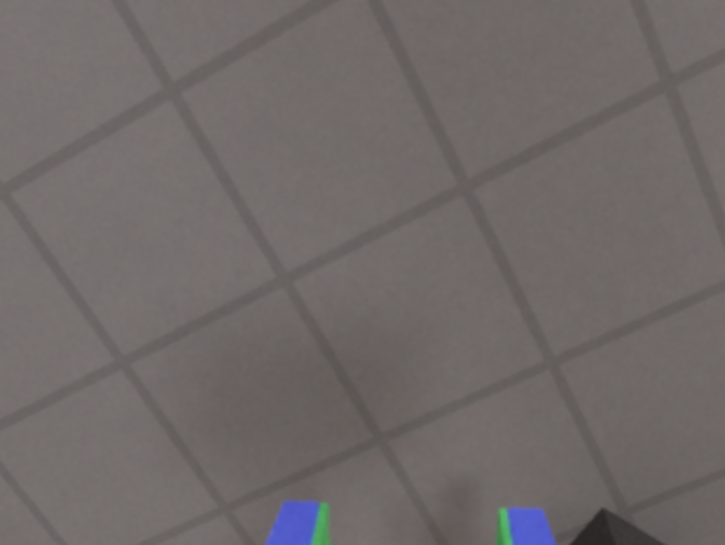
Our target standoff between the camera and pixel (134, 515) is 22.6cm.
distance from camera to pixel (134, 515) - 23.7cm
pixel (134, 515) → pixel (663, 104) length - 18.7cm
